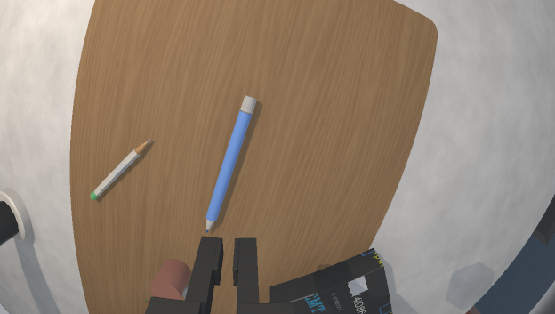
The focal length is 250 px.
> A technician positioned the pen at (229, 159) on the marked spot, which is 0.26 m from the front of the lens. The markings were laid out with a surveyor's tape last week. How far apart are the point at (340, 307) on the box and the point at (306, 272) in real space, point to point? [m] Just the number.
0.07
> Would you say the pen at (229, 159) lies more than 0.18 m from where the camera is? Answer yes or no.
yes
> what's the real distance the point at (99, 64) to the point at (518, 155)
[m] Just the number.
0.66
